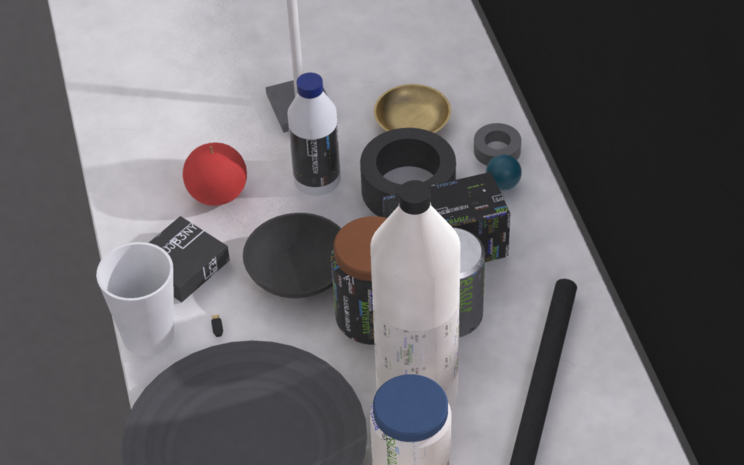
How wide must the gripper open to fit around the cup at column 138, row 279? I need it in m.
0.07 meters
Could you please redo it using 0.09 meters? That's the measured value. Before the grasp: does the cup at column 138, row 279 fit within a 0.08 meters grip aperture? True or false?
false
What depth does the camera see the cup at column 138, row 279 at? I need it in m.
2.23 meters
